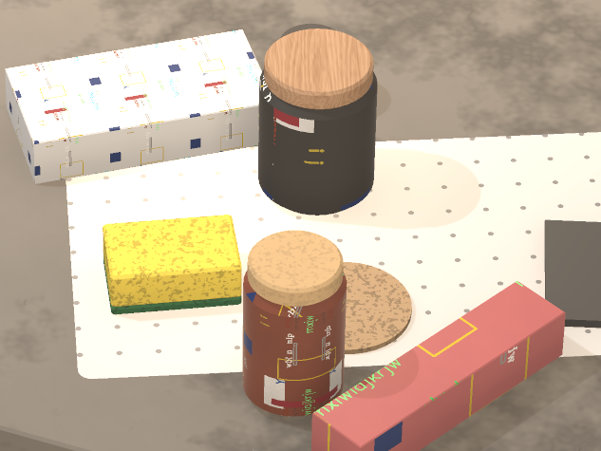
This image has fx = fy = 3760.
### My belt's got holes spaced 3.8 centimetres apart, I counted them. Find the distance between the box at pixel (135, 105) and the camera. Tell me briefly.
Somewhere near 259 centimetres.

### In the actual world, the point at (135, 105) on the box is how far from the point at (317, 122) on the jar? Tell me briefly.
~16 centimetres

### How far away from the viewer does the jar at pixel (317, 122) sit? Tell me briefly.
Looks like 250 centimetres.

